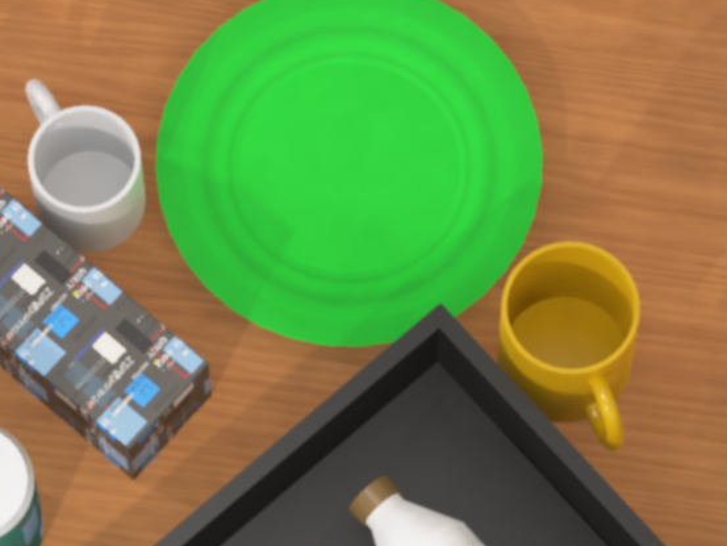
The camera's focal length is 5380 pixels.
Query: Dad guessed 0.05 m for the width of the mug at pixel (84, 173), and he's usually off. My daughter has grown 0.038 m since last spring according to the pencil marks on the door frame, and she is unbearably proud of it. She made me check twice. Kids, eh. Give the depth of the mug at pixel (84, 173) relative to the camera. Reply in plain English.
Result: Roughly 3.3 m.
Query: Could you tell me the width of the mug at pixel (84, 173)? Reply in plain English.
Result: 0.07 m, roughly.
